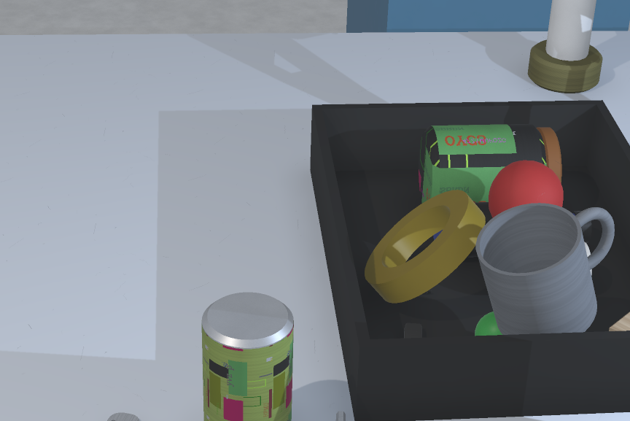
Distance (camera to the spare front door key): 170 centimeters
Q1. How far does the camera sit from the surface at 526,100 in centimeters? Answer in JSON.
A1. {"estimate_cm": 152.8}

